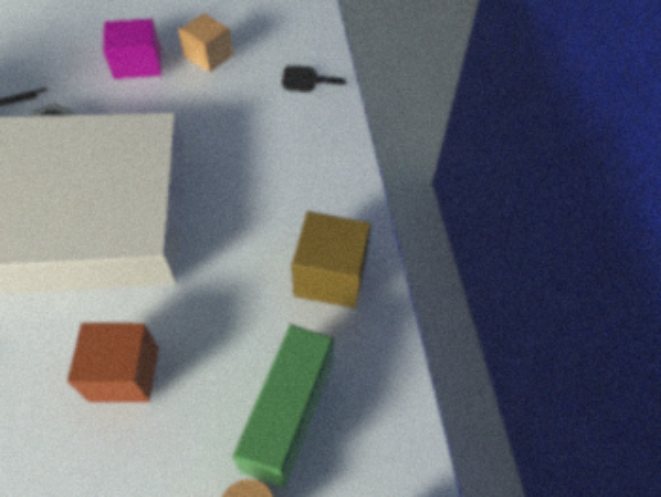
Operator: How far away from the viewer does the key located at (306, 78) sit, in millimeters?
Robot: ~466 millimeters.
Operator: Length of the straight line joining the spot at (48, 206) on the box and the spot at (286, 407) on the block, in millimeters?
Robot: ~189 millimeters.
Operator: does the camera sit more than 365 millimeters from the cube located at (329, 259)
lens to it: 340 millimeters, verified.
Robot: No.
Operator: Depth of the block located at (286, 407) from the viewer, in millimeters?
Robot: ~296 millimeters.
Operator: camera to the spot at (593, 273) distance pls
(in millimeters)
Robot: ~717 millimeters.
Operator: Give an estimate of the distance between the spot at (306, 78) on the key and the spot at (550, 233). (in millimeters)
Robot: ~495 millimeters.
